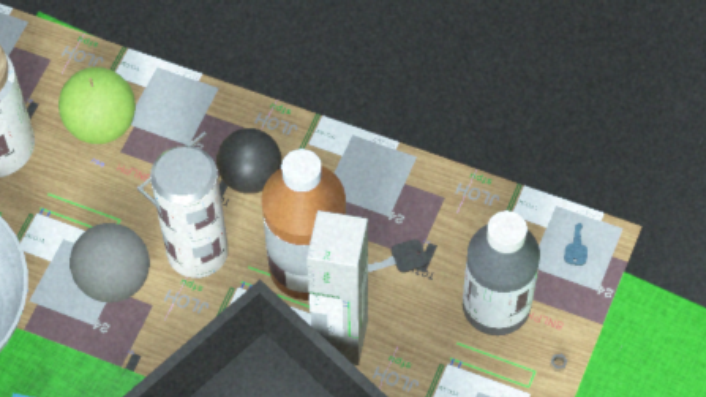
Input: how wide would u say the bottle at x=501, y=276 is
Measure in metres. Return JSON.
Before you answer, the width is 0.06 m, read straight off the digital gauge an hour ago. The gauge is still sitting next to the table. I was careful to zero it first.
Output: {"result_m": 0.06}
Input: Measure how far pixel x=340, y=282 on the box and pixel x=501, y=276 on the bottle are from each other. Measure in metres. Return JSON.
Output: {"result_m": 0.15}
